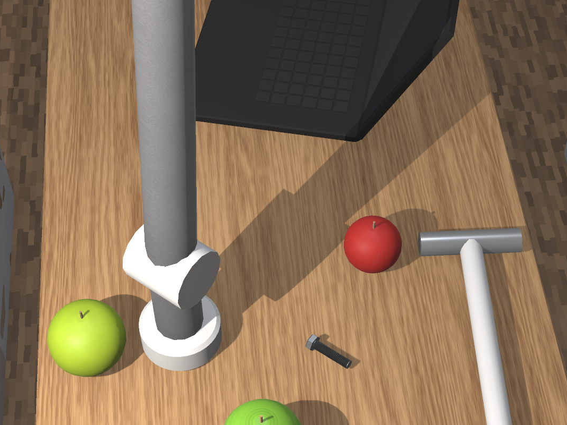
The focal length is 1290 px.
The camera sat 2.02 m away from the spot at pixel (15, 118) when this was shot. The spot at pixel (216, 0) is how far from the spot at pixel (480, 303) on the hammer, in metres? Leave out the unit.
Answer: 0.46
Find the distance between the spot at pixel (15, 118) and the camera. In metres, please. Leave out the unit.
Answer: 2.02
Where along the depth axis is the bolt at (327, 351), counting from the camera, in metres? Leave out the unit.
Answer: 1.08
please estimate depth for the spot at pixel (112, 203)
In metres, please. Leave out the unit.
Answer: 1.2
